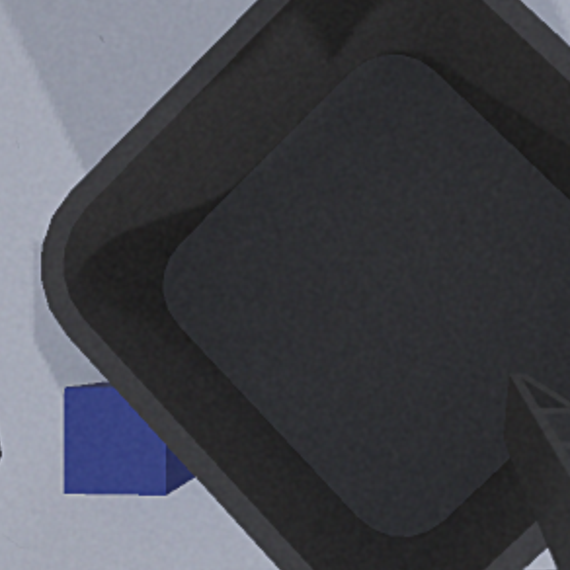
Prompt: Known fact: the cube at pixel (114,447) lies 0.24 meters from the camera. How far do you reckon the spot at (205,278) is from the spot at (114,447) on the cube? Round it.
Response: Around 0.06 meters

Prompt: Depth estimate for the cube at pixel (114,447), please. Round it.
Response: 0.24 meters

